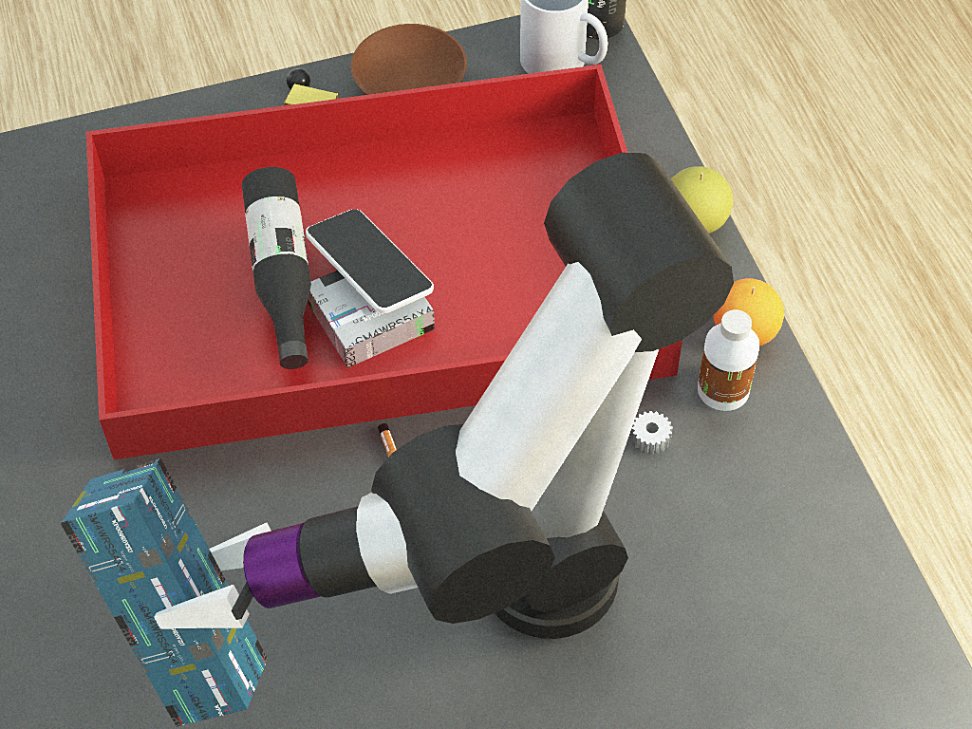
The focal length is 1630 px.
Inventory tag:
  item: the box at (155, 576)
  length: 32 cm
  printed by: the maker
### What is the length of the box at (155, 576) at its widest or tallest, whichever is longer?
I'll go with the given 32 cm.

